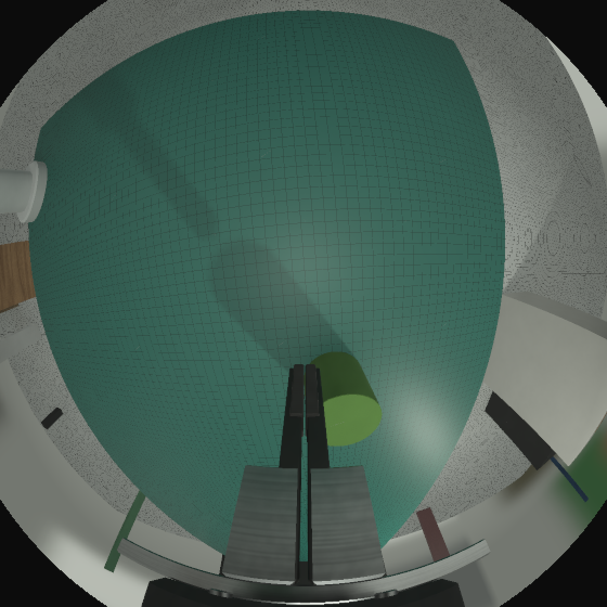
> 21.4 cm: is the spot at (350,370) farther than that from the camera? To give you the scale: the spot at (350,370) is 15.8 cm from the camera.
no
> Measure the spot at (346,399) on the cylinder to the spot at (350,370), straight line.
Straight line: 3.1 cm.
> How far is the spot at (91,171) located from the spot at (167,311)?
I get 18.3 cm.
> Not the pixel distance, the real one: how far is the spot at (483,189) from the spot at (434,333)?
15.3 cm
